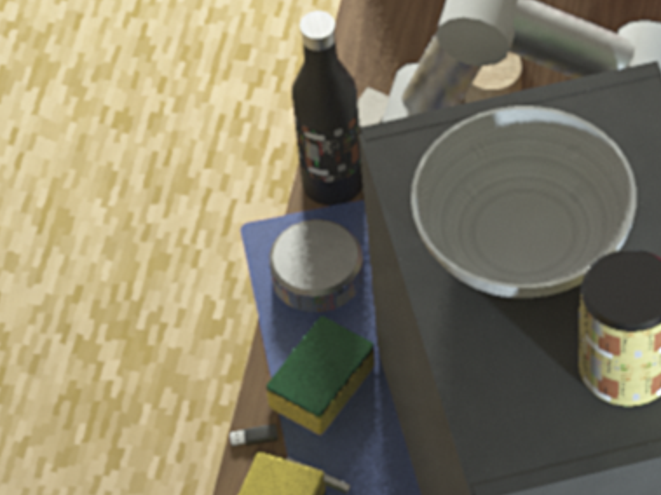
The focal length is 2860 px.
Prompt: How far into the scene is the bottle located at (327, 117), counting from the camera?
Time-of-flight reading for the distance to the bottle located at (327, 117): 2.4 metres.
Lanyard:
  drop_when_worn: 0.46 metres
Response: 2.4 metres.

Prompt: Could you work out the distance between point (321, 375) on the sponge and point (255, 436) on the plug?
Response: 0.07 metres.

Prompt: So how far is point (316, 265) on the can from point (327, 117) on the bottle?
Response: 0.13 metres.

